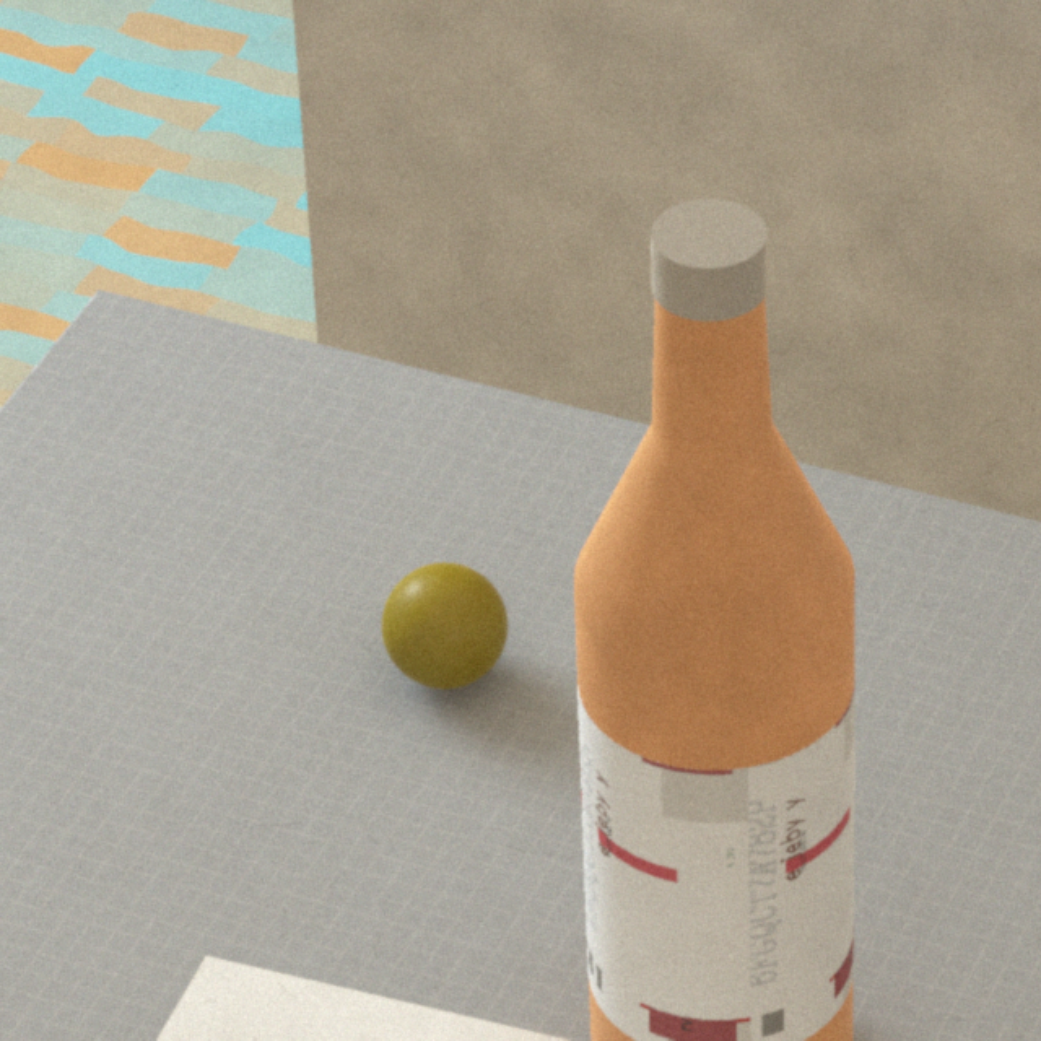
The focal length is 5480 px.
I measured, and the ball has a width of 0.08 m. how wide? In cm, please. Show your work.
Physical size = 8.0 cm (as stated)
So the width is 8.0 cm.
